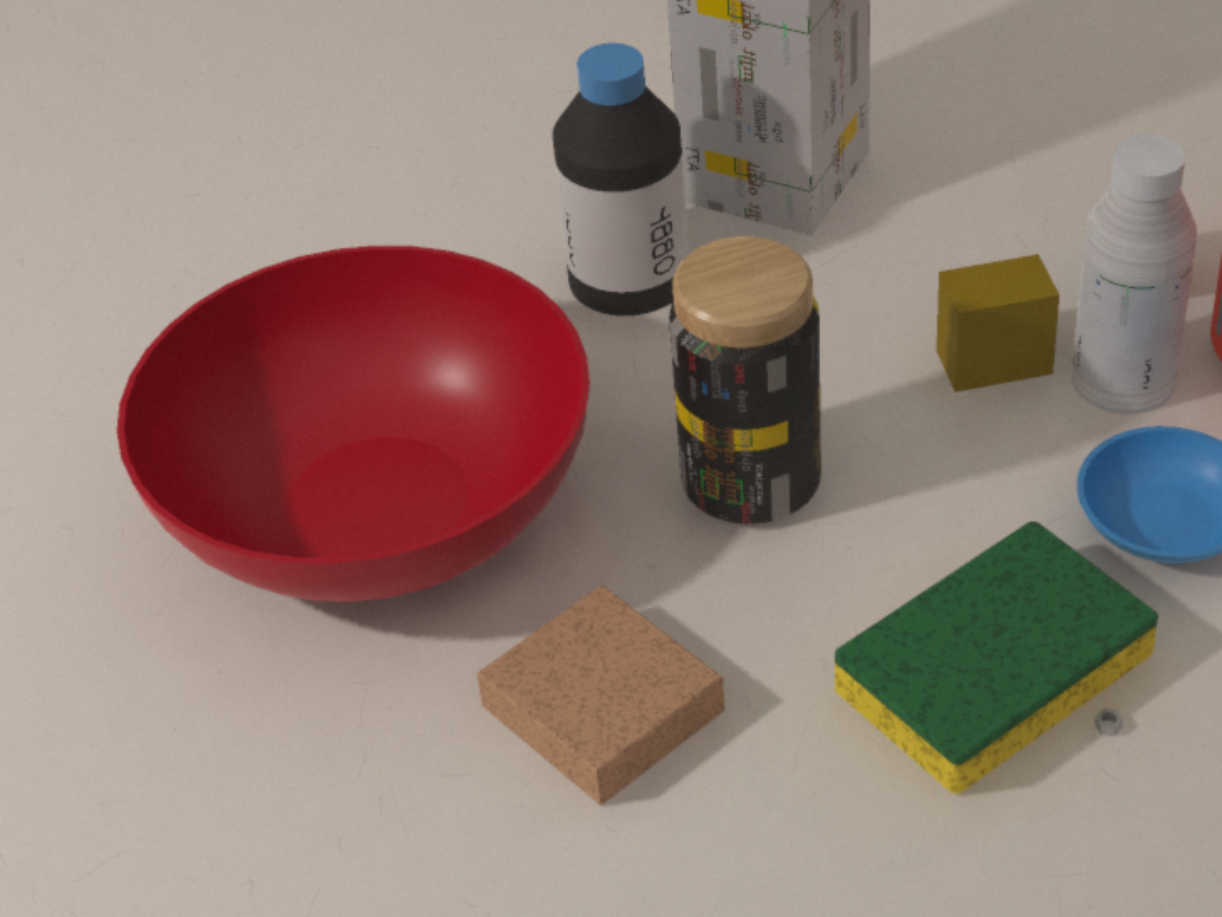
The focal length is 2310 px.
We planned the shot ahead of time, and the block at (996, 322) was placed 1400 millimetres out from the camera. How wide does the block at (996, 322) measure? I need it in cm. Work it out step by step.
Distance from the camera = 140.0 cm, as given
Edges: (937, 333), (1056, 312)
Span in the image = √((1056 − 937)² + (333 − 312)²) = 121 px
True span = distance from the camera × span in the image ÷ focal length = 140.0 × 121 ÷ 2310 = 7.3 cm
